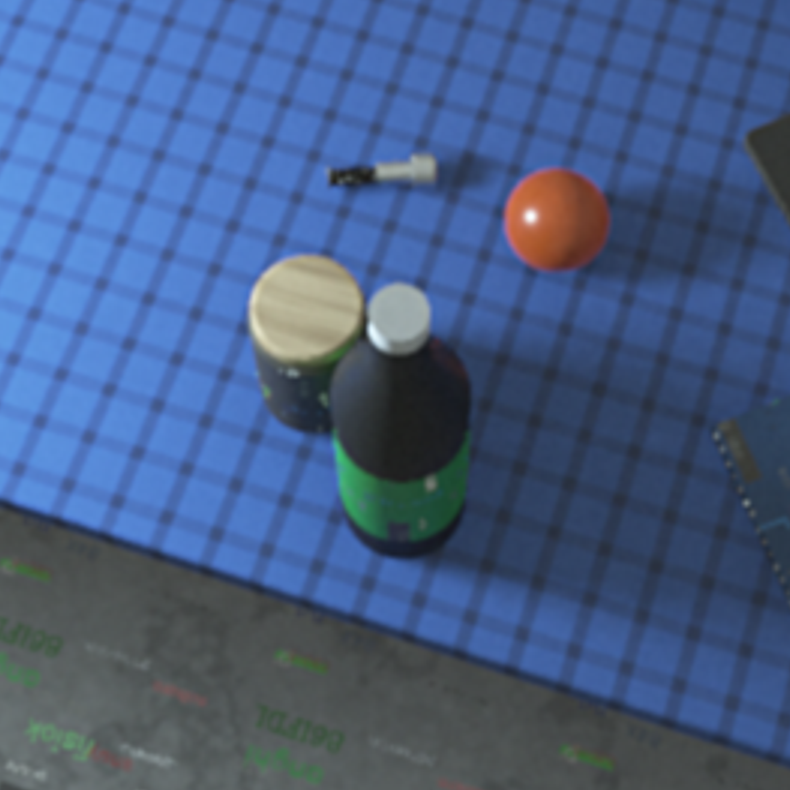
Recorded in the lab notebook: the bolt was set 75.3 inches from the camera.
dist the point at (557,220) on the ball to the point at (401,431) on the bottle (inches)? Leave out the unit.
13.7
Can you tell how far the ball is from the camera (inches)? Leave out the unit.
72
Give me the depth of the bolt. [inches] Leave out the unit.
75.3
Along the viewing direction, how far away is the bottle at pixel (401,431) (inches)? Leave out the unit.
60.2
